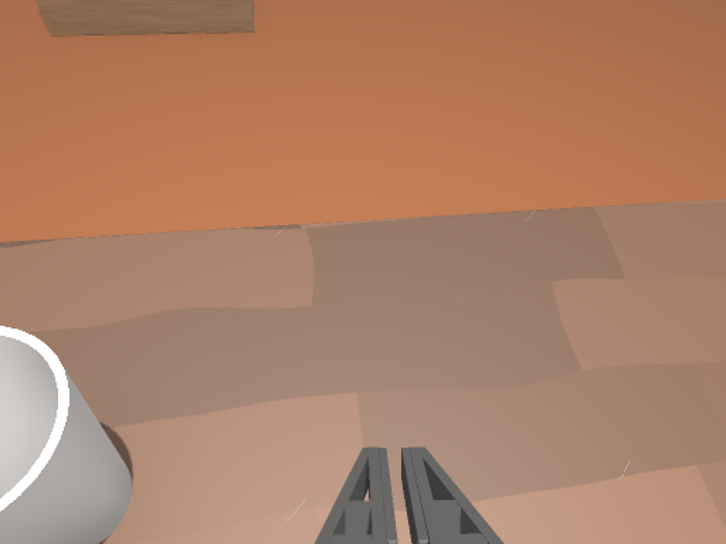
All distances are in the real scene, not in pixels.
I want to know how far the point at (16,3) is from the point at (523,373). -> The point at (16,3) and the point at (523,373) are 89.2 inches apart.
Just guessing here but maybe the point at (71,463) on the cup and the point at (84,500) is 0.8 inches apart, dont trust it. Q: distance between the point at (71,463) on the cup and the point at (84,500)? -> In the real scene, the point at (71,463) on the cup and the point at (84,500) are separated by 1.2 inches, point to point.
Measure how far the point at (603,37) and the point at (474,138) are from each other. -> In the real scene, the point at (603,37) and the point at (474,138) are separated by 30.6 inches, point to point.
